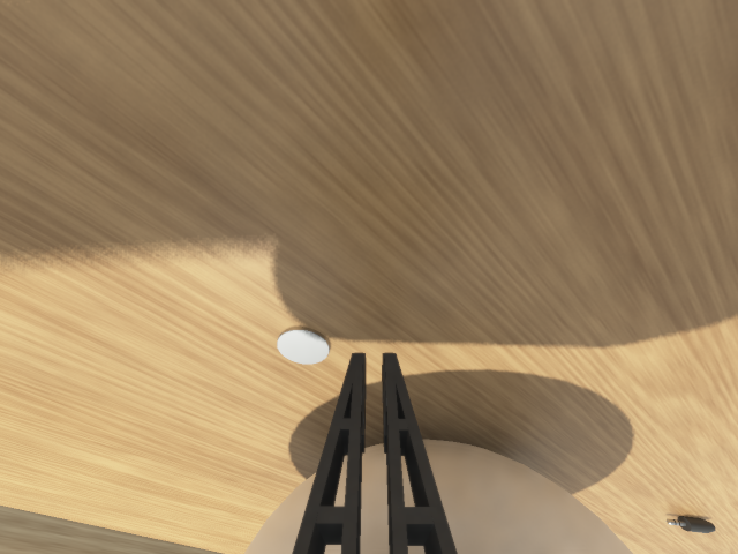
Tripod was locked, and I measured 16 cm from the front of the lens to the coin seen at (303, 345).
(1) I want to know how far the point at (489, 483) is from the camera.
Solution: It's 15.2 cm away.
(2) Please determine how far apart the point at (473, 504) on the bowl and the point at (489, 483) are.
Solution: I get 1.9 cm.
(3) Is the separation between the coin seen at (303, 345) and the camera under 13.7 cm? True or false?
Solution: false
